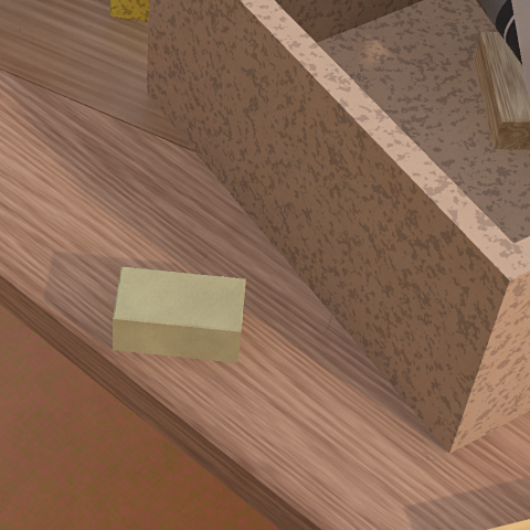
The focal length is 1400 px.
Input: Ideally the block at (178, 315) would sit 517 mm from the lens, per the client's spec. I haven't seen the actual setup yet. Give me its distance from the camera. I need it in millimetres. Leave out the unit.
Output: 629
